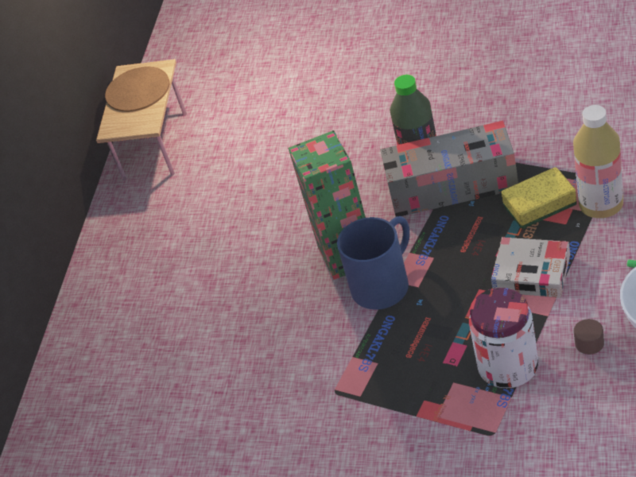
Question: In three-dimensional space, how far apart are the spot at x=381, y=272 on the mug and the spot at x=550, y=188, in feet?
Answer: 0.9ft

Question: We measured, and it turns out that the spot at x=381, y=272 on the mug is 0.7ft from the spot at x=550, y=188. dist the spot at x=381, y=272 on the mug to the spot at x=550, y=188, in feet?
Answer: 0.7ft

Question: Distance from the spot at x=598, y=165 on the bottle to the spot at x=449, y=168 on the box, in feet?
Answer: 0.5ft

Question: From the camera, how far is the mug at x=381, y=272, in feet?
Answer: 4.4ft

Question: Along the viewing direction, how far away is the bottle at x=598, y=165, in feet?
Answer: 4.4ft

